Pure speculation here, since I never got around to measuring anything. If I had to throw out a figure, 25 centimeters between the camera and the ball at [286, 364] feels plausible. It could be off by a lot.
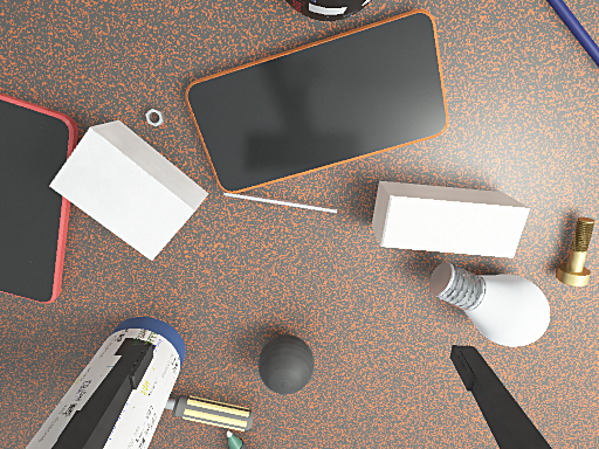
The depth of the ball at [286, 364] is 26 centimeters.
